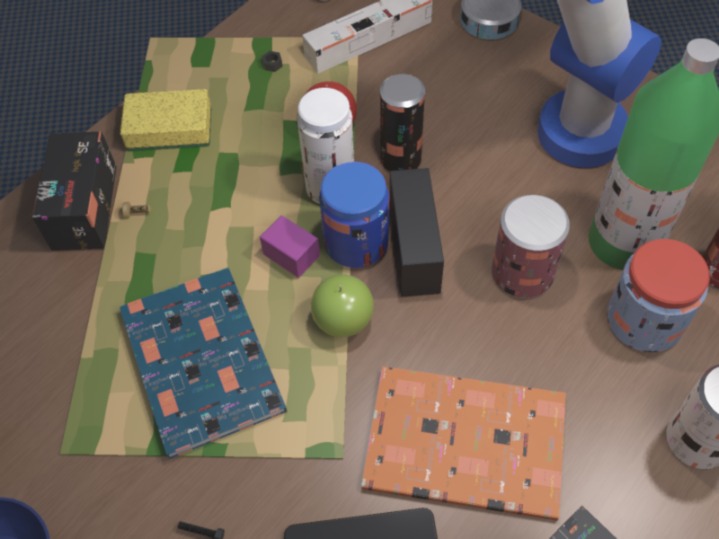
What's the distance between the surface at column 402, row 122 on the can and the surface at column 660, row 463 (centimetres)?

~47.7 centimetres

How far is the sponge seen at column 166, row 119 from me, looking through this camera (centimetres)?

~113.3 centimetres

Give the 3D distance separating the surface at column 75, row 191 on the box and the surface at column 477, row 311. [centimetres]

~49.3 centimetres

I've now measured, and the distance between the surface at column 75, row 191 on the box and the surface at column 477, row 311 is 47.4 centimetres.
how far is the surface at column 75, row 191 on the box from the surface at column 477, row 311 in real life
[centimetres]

47.4 centimetres

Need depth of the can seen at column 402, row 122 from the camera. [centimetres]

~99.5 centimetres

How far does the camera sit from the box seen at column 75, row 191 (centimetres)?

~99 centimetres

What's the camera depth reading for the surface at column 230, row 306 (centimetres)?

~96.9 centimetres

